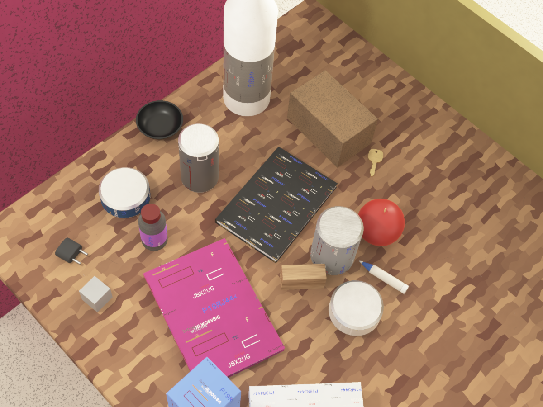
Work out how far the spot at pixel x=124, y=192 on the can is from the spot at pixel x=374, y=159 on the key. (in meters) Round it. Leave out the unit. 0.4
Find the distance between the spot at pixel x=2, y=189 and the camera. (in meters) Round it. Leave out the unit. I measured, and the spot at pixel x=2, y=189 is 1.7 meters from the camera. 1.7
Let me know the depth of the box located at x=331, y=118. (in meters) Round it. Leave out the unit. 1.4
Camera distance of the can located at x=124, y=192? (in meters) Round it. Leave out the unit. 1.3
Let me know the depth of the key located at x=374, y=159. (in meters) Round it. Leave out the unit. 1.4
